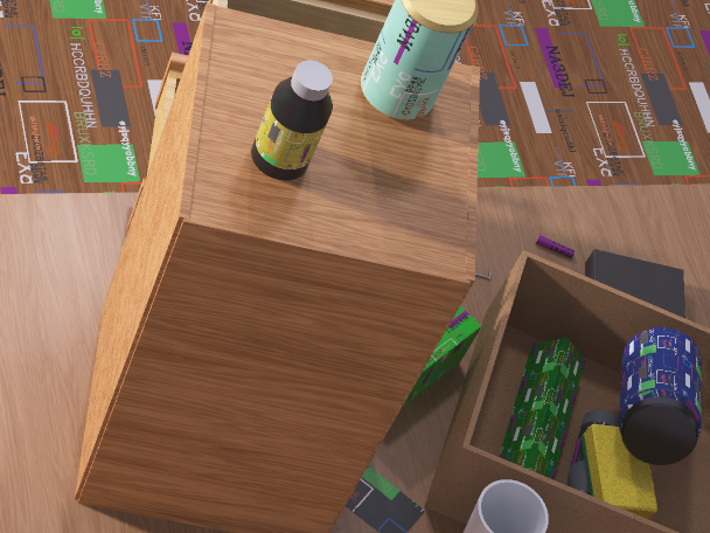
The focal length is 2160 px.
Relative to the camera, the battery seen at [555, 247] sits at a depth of 2.39 m.
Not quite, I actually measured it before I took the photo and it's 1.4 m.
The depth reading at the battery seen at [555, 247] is 1.4 m.
